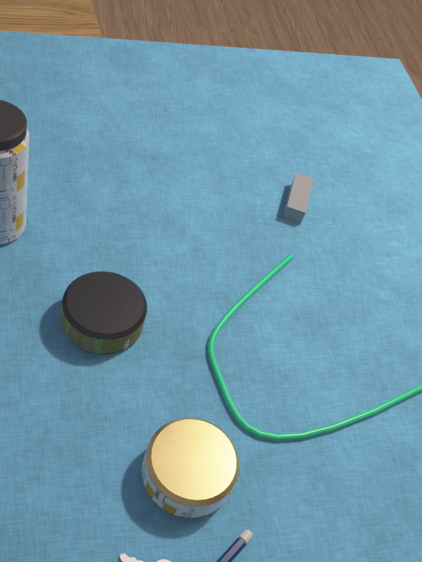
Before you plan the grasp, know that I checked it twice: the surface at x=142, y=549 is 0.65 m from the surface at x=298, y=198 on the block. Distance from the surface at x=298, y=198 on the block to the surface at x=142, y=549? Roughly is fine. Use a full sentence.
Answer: Going straight from the surface at x=298, y=198 on the block to the surface at x=142, y=549 covers 0.65 m.
